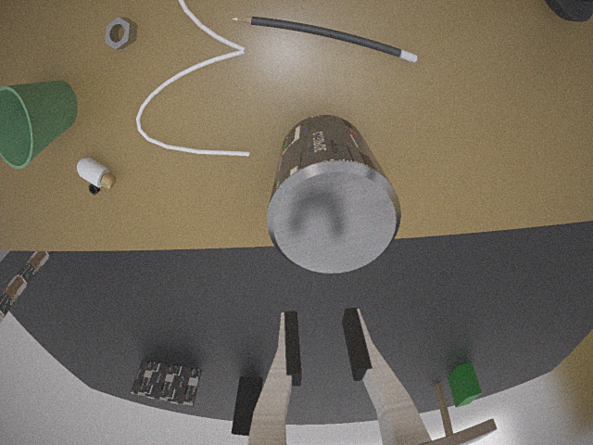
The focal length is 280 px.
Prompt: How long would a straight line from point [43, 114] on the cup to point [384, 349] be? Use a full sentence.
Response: A straight line from point [43, 114] on the cup to point [384, 349] would be 92.6 inches long.

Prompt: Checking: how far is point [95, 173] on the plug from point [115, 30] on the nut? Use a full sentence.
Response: The vector from point [95, 173] on the plug to point [115, 30] on the nut has a length of 5.6 inches.

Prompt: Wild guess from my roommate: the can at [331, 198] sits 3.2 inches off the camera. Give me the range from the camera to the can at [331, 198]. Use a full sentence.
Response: The range from the camera to the can at [331, 198] is 5.3 inches.

